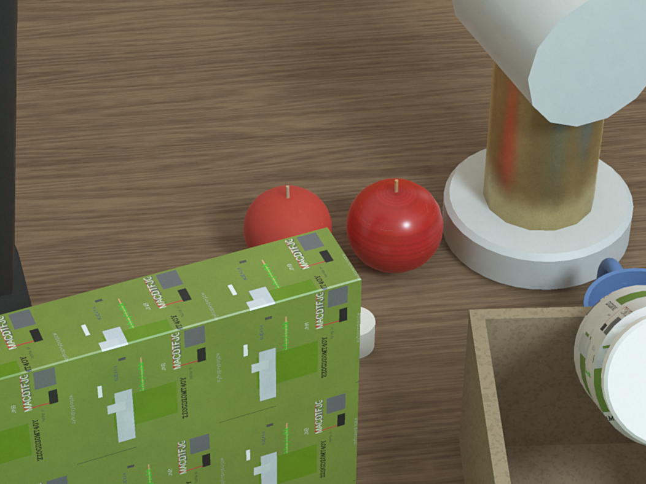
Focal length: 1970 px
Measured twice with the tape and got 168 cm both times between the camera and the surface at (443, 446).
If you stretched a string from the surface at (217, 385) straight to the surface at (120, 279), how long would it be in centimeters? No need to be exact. 40
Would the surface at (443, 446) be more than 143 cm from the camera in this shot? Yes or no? yes
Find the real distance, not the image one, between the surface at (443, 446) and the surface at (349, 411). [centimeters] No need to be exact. 16
